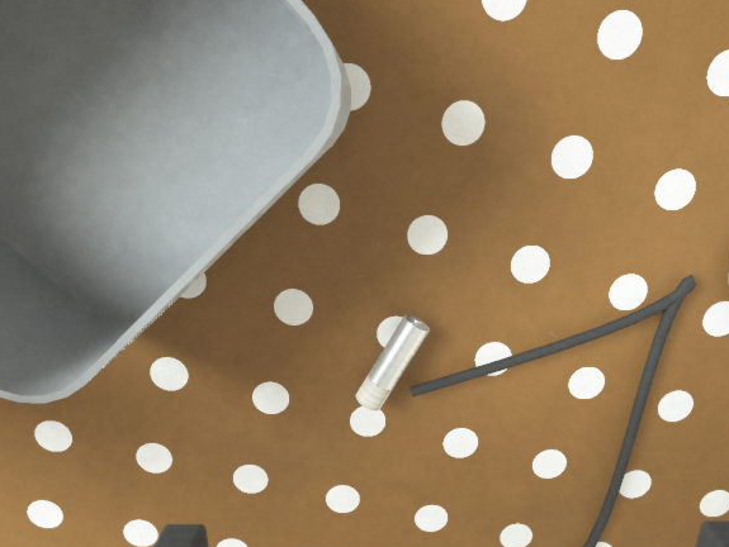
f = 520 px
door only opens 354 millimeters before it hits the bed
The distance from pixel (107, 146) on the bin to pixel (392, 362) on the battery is 159 millimeters.
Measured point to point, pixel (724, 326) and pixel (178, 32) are 290 millimeters apart.
